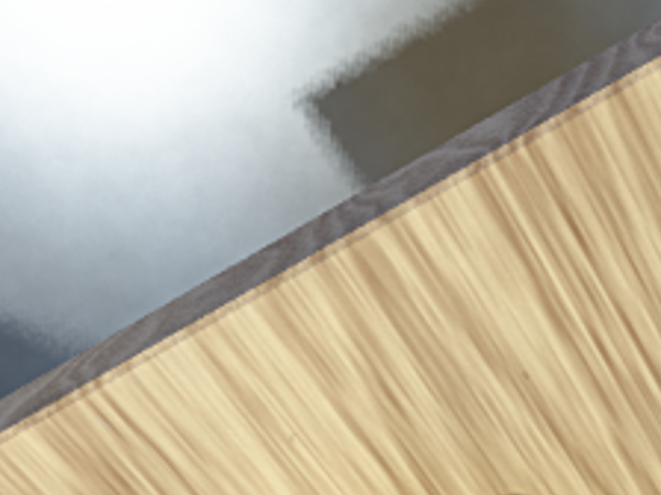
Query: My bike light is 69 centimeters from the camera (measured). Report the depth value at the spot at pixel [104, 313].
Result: Approx. 123 centimeters.
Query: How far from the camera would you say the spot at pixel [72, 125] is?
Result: Approx. 114.6 centimeters.
